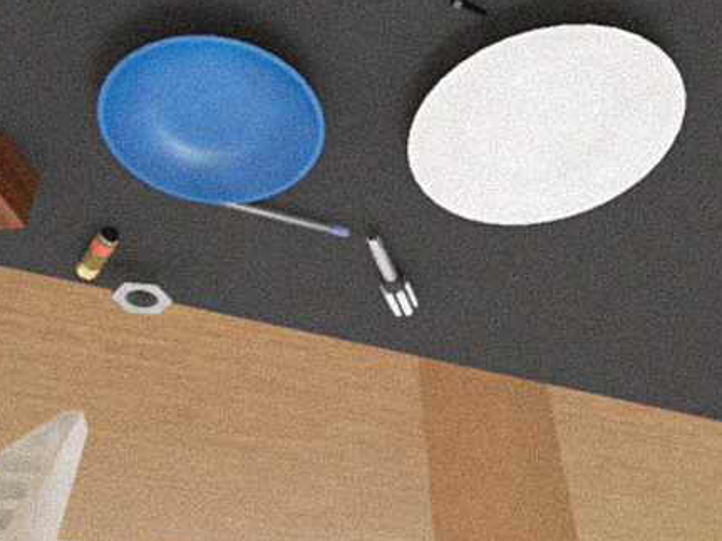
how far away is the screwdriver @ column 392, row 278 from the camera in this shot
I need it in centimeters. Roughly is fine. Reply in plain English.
54 cm or so.
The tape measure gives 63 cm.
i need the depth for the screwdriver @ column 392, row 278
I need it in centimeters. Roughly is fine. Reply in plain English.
You said it's 63 cm.
